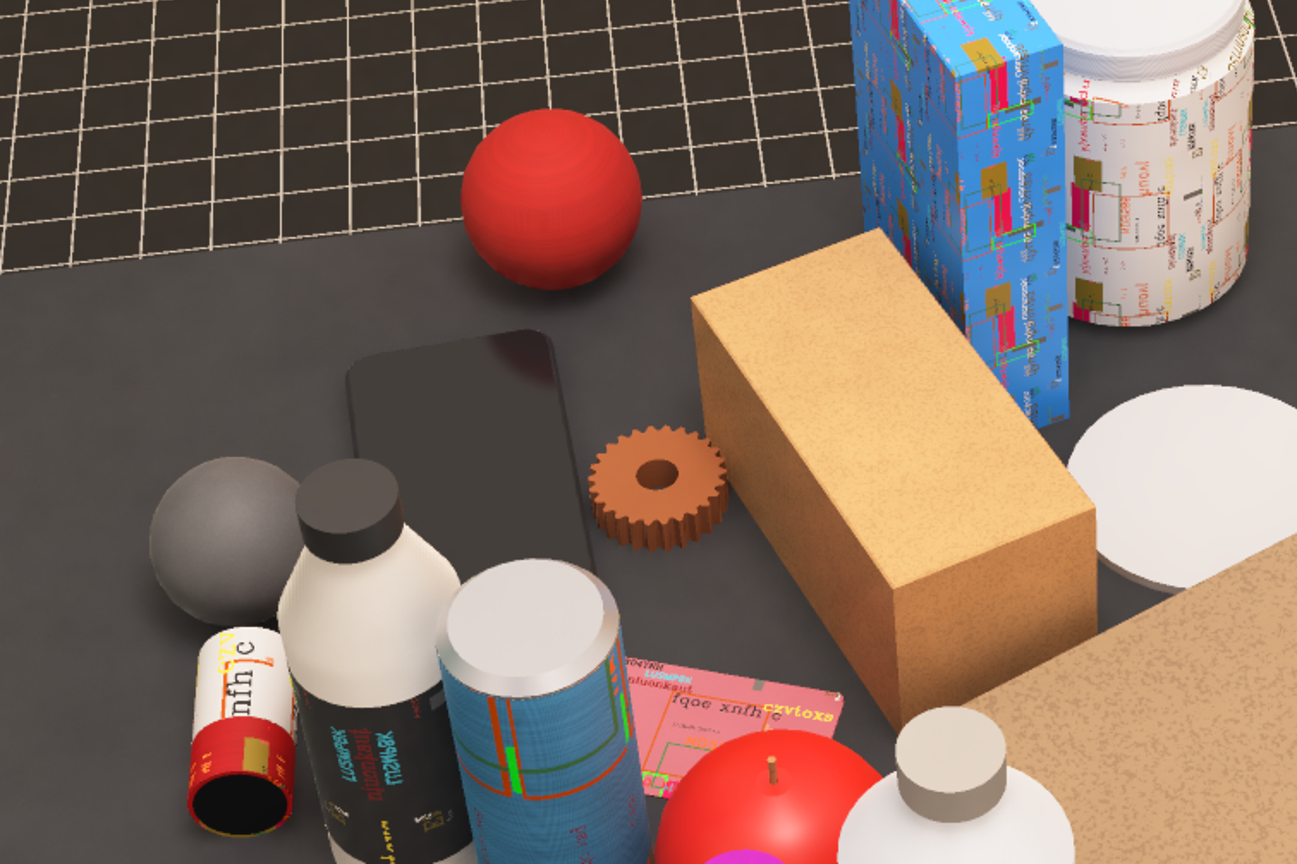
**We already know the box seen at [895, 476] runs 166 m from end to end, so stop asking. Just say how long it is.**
It looks closer to 166 mm, so I'd double-check that 166 m.

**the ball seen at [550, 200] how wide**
about 65 mm

